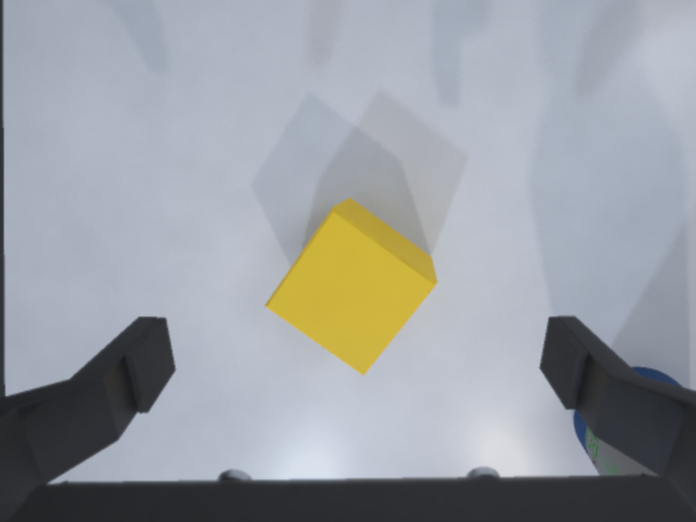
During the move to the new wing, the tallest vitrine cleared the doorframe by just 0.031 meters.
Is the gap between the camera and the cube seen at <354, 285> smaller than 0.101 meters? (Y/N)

N

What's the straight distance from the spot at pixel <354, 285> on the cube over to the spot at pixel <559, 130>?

0.11 meters

